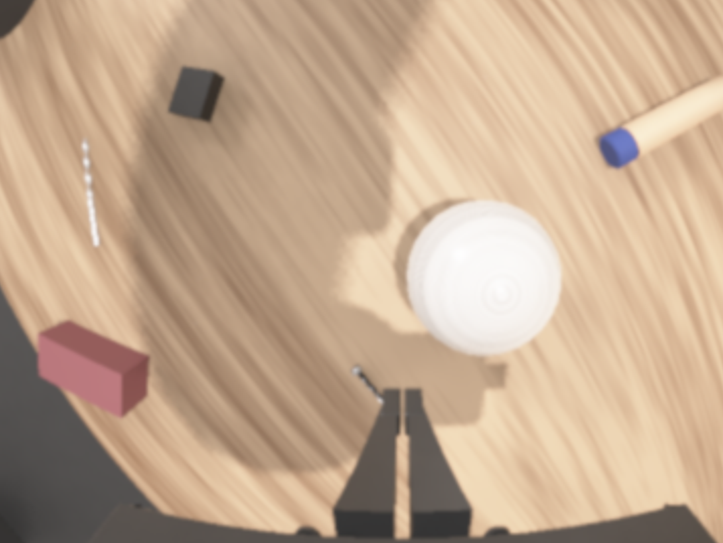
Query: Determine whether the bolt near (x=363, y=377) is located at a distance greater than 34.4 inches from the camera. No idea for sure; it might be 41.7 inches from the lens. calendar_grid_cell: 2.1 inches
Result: No.
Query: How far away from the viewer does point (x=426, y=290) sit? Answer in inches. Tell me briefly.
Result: 5.3 inches, roughly.
